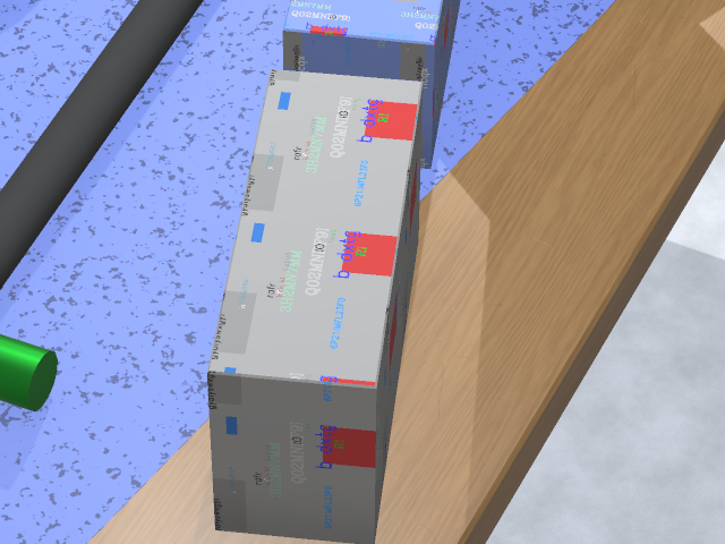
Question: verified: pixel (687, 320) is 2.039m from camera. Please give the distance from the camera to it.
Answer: Depth: 2.039m.

